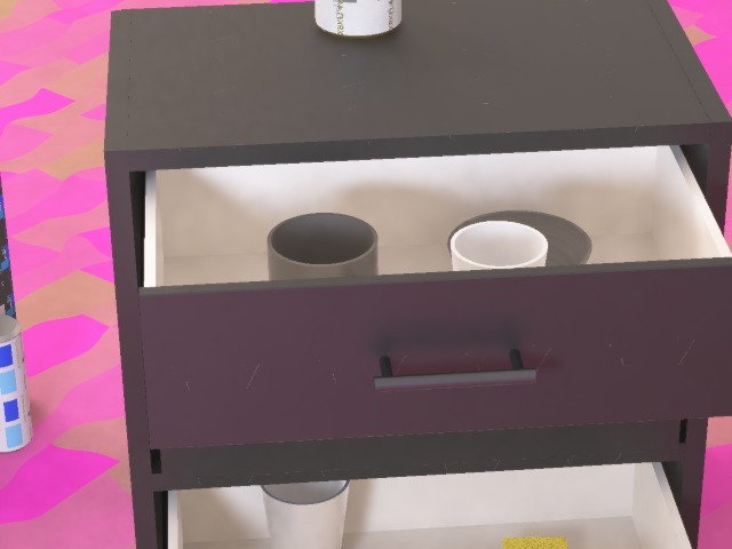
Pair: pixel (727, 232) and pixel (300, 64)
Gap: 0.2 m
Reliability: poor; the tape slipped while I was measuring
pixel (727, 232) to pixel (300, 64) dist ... 0.87 m
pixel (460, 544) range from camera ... 1.89 m
